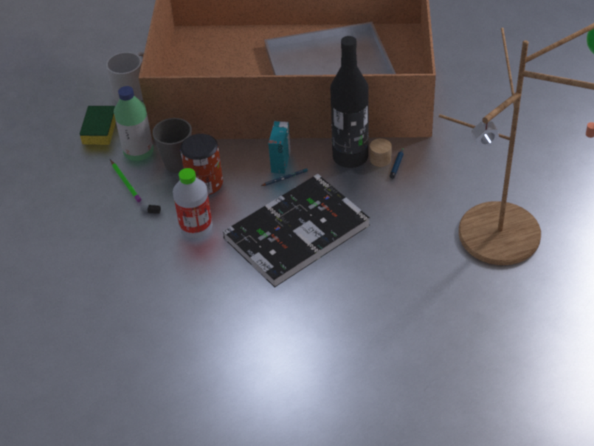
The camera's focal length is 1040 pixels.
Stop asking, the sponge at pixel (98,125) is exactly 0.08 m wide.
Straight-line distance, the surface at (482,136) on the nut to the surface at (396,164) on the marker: 0.54 m.
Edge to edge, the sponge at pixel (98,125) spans 0.08 m.
